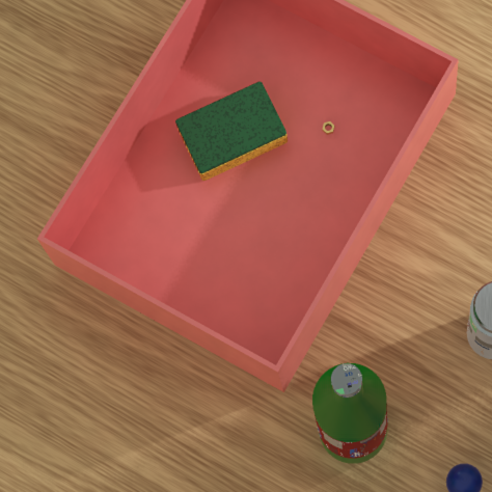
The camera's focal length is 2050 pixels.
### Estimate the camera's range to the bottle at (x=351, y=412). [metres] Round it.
2 meters

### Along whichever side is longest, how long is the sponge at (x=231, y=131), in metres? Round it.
0.1 meters

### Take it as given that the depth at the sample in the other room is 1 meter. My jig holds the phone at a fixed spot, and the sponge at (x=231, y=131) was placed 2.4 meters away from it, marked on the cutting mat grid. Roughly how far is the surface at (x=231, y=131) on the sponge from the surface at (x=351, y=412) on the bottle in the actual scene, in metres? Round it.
0.4 meters

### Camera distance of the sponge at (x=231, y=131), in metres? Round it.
2.4 meters

